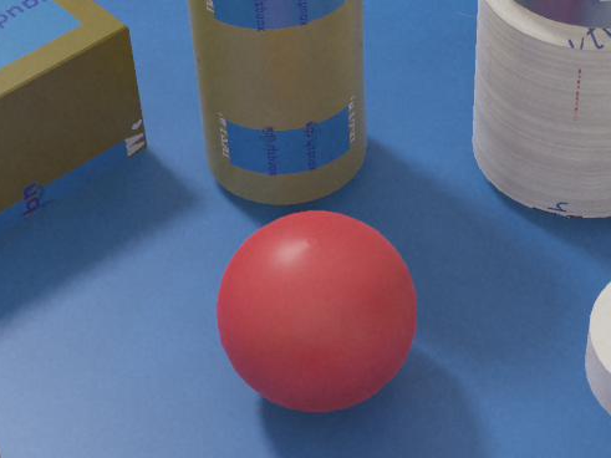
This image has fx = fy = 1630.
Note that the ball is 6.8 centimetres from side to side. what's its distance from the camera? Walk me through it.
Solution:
Real size ≈ 6.8 cm (given)
Edges: (217, 311), (416, 311)
Size in the image = 416 − 217 = 199 px
Distance = focal length × real size ÷ size in the image = 1630 × 6.8 ÷ 199 = 55.7 cm
